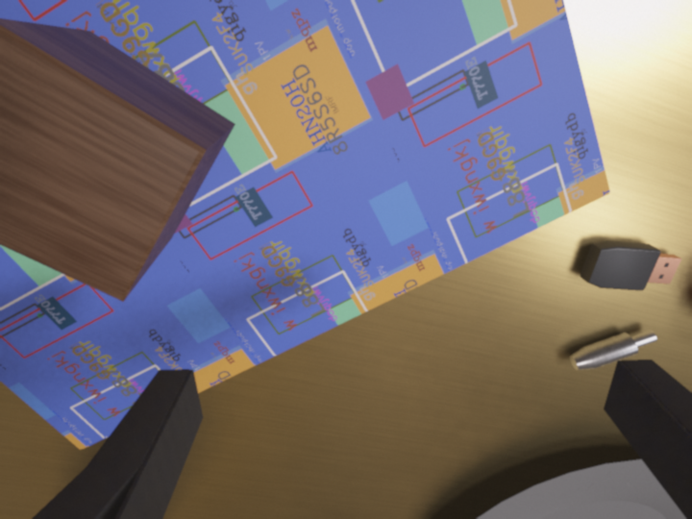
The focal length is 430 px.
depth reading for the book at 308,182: 14.5 cm
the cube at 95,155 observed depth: 9.3 cm
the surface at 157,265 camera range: 15.3 cm
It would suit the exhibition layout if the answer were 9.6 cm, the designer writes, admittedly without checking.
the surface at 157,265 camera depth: 15.3 cm
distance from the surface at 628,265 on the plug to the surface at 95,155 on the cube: 18.8 cm
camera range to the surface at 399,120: 13.9 cm
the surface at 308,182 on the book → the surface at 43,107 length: 7.5 cm
